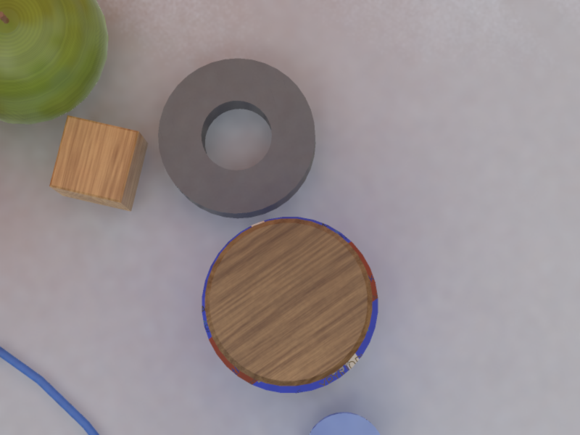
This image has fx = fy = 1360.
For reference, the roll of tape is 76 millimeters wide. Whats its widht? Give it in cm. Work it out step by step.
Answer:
Real size = 7.6 cm (as stated)
There's nothing to calculate: the width is 7.6 cm.
